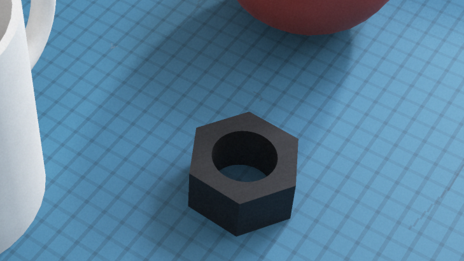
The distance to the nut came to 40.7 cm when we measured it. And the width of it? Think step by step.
Depth = 40.7 cm (your figure)
Edge pixels: (190, 171), (296, 177)
Apparent size = √((296 − 190)² + (177 − 171)²) = 106 px
Focal length ≈ 950 px
Real size = depth × apparent size ÷ focal length = 40.7 × 106 ÷ 950 = 4.5 cm
